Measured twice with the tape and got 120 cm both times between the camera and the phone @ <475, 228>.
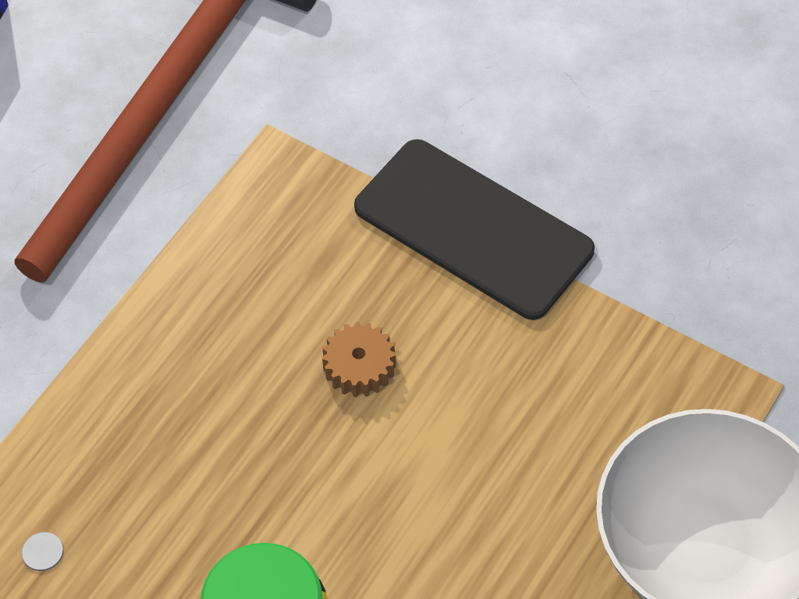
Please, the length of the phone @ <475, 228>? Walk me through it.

Distance from the camera = 120.0 cm (as stated)
Opposite edges: (381, 170), (568, 284)
Apparent span = √((568 - 381)² + (284 - 170)²) = 219 px
Focal length ≈ 1830 px
Actual span = distance from the camera · apparent span / focal length = 120.0 · 219 / 1830 = 14.4 cm
